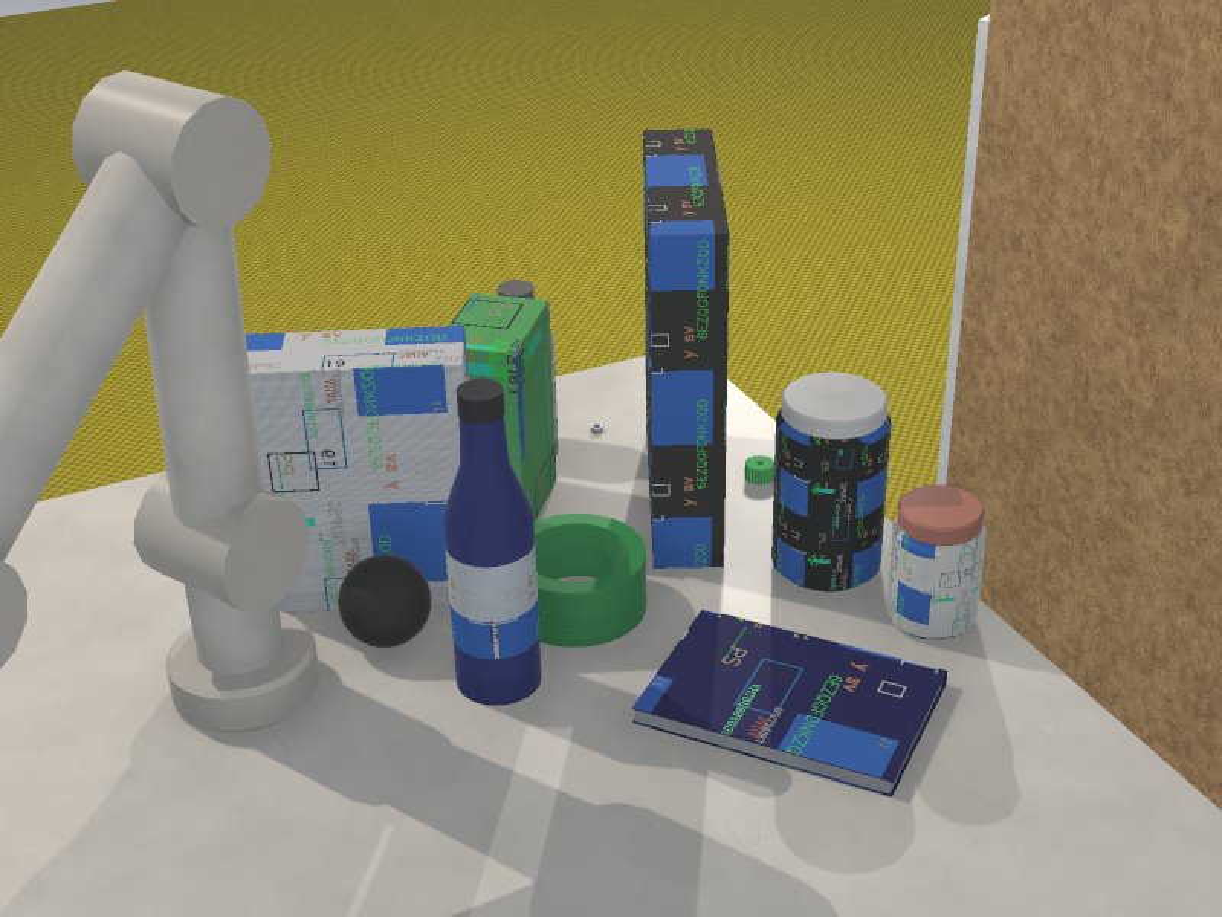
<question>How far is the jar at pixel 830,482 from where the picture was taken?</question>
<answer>~124.8 centimetres</answer>
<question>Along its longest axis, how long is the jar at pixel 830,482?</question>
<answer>~16.2 centimetres</answer>
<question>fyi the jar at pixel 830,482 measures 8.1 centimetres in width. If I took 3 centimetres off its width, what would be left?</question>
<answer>5.1 centimetres</answer>
